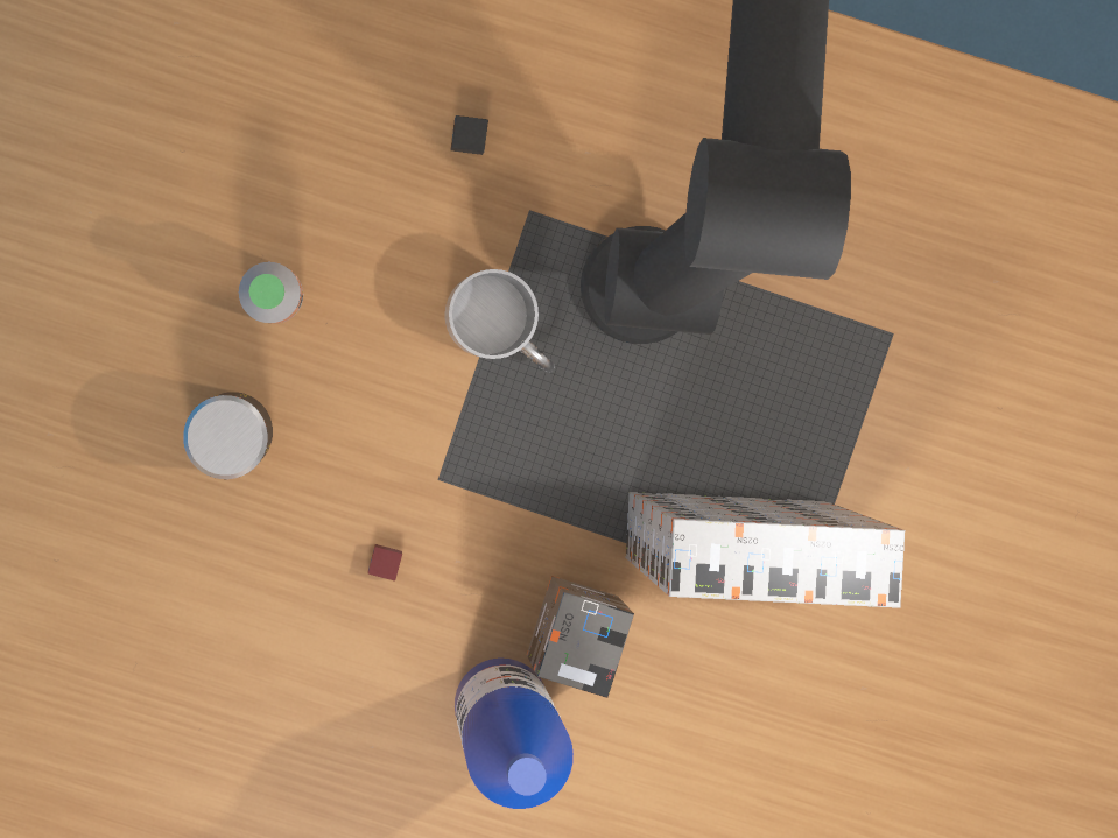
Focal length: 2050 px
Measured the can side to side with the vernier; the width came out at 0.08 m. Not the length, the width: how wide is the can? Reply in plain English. 0.08 m
